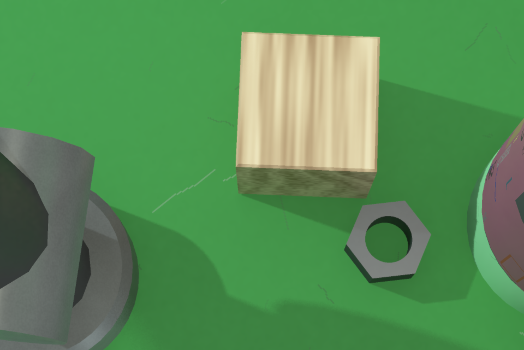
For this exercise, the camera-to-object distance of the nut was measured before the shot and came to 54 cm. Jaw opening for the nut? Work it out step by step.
Distance = 54.0 cm (from the question)
Edges: (353, 227), (421, 256)
Size in pixels = √((421 − 353)² + (256 − 227)²) = 74 px
Focal length ≈ 1250 px
Physical size = distance × size in pixels / focal length = 54.0 × 74 / 1250 = 3.2 cm
